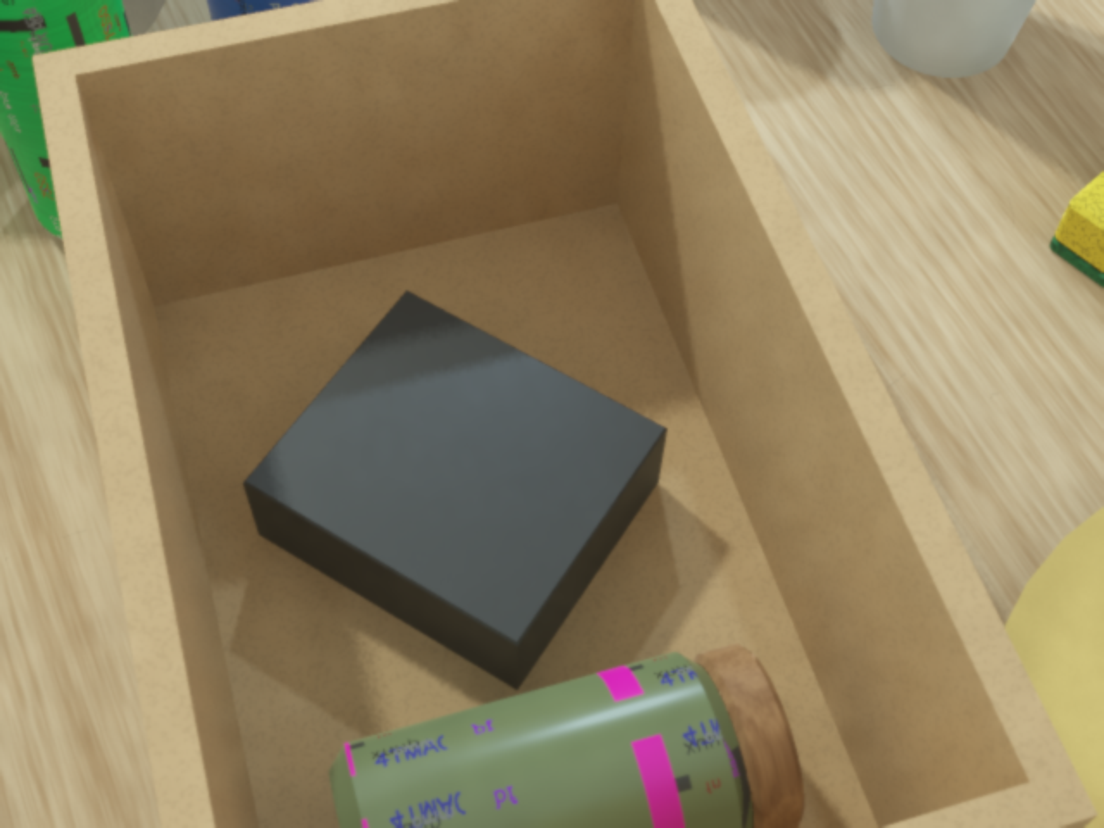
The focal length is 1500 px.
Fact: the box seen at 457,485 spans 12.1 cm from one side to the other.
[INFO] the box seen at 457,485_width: 12.1 cm
